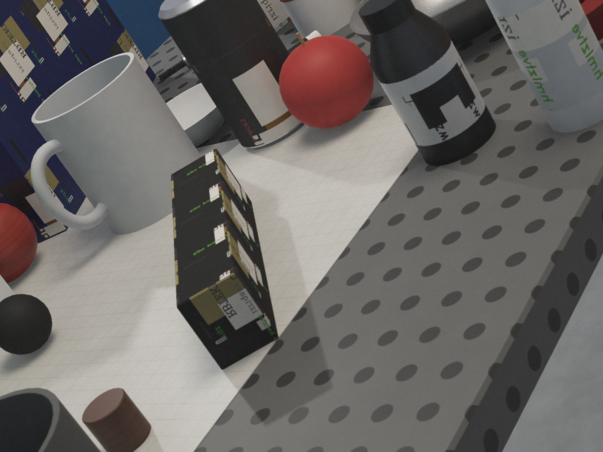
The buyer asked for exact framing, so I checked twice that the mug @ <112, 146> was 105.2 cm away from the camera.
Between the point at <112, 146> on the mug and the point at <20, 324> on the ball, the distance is 17.8 cm.
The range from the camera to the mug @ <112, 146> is 105.2 cm.
